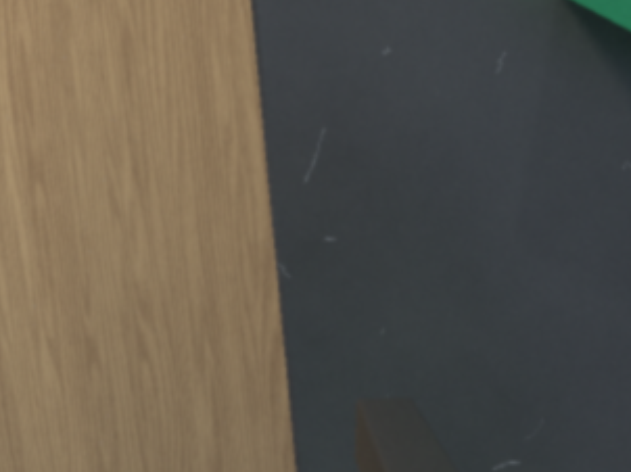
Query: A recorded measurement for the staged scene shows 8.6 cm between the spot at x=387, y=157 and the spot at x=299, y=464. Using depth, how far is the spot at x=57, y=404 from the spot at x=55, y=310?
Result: Roughly 9.6 cm
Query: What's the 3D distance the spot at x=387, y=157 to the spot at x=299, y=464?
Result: 8.6 cm
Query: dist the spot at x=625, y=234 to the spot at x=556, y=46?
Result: Roughly 5 cm
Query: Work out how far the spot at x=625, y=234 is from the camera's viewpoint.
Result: Roughly 20.2 cm
